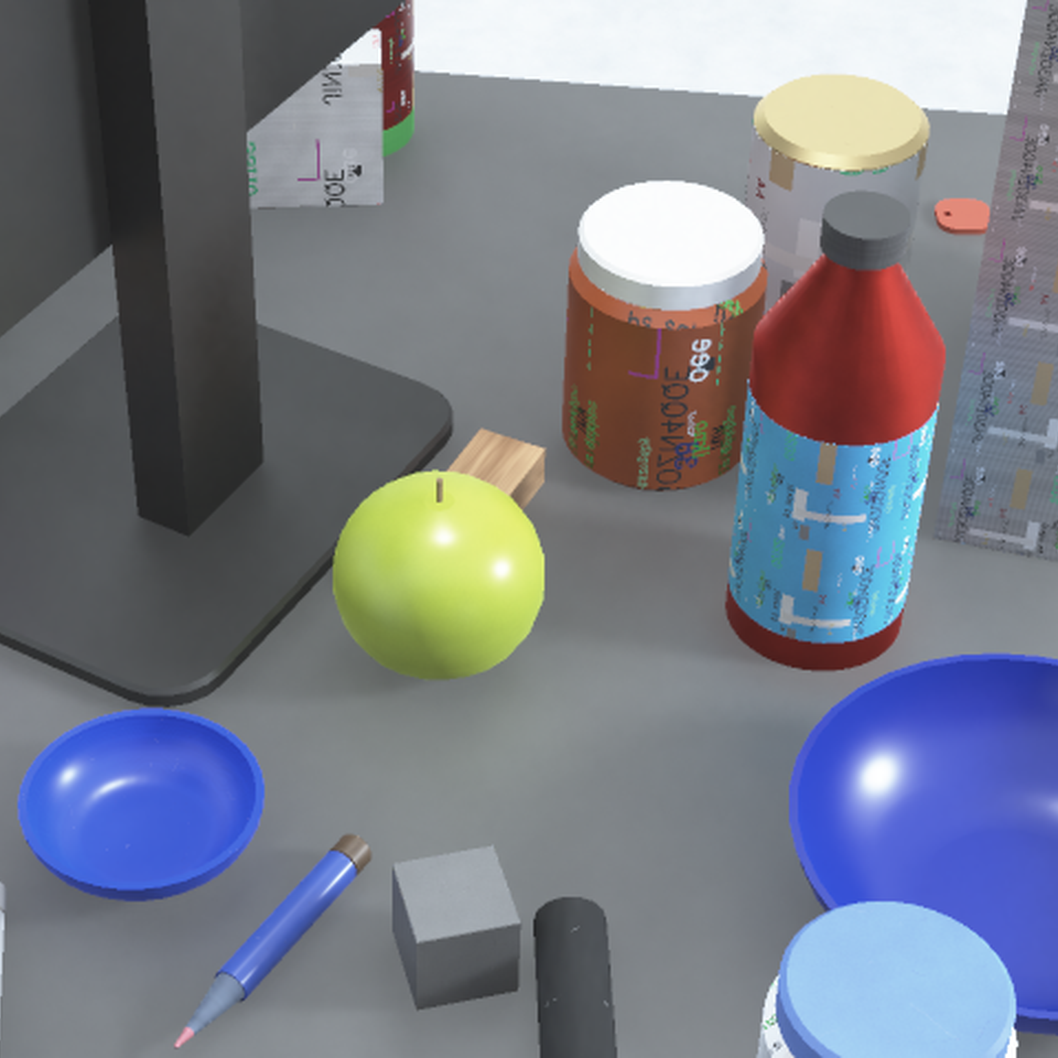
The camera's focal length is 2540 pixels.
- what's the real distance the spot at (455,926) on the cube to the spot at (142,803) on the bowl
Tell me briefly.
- Approximately 14.4 centimetres.
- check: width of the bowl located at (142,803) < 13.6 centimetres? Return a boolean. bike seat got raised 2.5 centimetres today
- true
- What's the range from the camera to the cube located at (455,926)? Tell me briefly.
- Around 83.4 centimetres.
